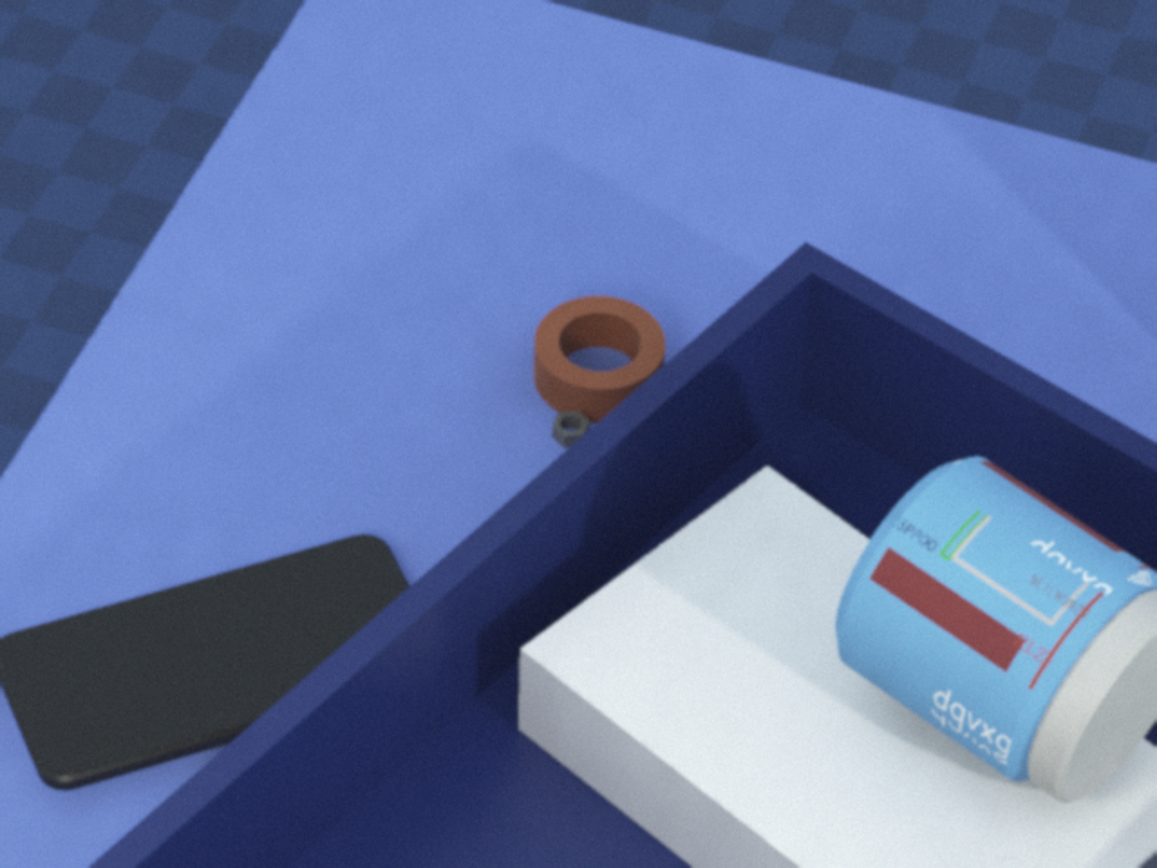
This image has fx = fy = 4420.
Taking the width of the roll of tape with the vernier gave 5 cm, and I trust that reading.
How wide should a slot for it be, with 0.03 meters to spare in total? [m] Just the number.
0.08
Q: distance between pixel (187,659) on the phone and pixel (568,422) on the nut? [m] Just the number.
0.18
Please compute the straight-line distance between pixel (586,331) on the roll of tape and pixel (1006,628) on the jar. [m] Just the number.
0.29
